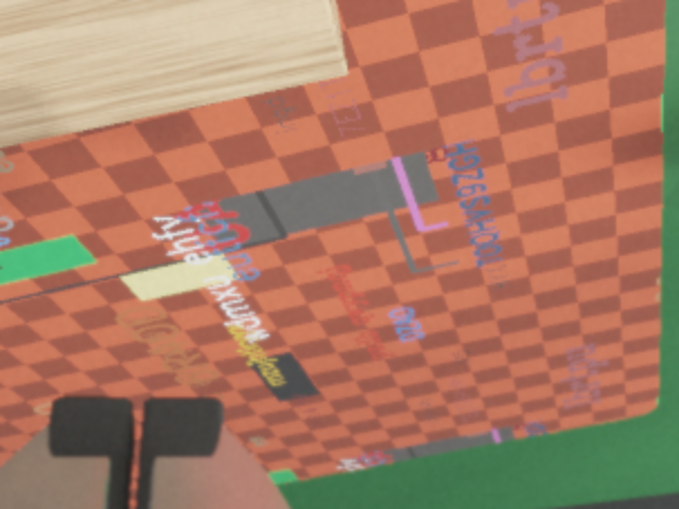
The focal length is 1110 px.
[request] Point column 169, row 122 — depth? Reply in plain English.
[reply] 28.9cm or so.
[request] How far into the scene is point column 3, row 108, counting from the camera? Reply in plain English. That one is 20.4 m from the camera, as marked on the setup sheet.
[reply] It looks closer to 20.4cm, so I'd double-check that 20.4 m.
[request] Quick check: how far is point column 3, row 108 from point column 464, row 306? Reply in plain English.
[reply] About 23.7cm.
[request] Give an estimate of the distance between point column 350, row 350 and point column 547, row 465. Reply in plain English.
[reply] Roughly 20.3cm.
